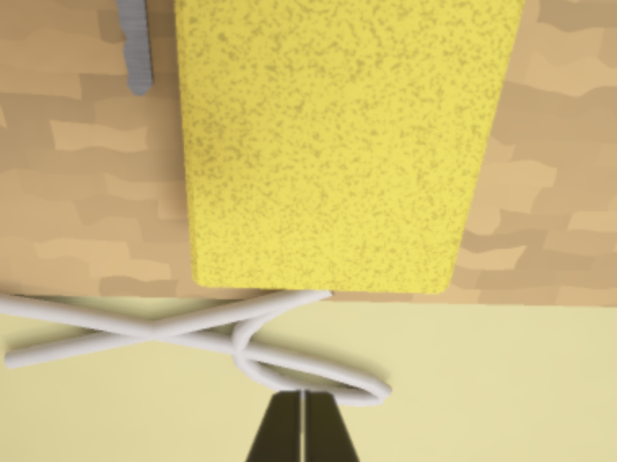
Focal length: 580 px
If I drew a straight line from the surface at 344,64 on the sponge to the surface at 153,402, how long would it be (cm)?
17 centimetres
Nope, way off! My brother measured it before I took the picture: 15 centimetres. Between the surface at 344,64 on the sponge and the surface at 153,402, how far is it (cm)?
15 centimetres
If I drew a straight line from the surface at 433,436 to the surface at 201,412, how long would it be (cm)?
9 centimetres
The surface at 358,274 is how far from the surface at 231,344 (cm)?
6 centimetres
